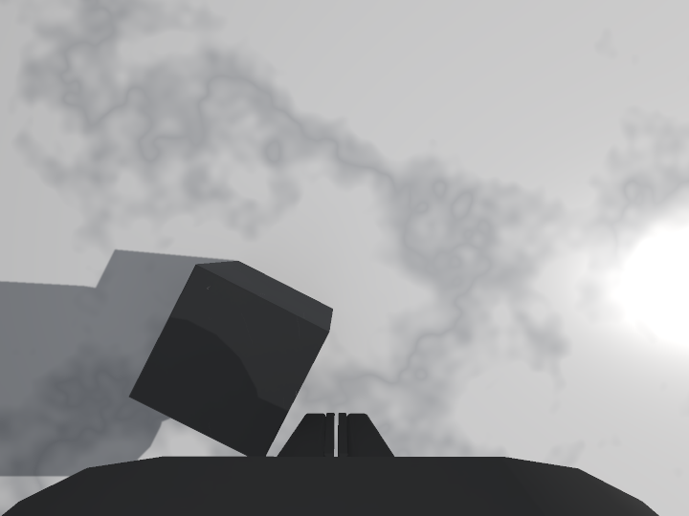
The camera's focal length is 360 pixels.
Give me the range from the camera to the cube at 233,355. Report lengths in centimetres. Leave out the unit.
8.3
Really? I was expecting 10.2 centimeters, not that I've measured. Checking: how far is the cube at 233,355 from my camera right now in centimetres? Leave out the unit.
8.3
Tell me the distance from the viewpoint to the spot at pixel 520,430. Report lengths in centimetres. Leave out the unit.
11.9
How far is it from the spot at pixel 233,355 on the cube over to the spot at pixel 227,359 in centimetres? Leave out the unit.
0.2
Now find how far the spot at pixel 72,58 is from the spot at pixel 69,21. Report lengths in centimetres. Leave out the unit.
1.2
